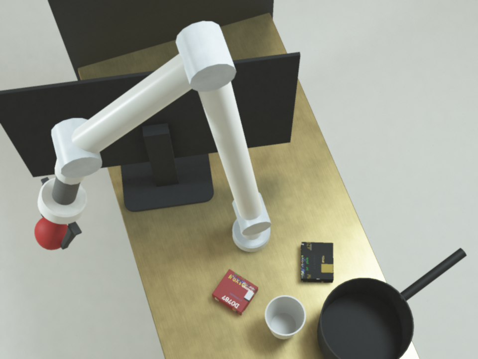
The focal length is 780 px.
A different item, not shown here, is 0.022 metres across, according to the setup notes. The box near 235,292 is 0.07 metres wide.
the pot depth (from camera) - 1.53 metres
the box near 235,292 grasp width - 0.07 metres
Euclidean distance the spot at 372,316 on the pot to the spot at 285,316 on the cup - 0.17 metres
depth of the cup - 1.54 metres
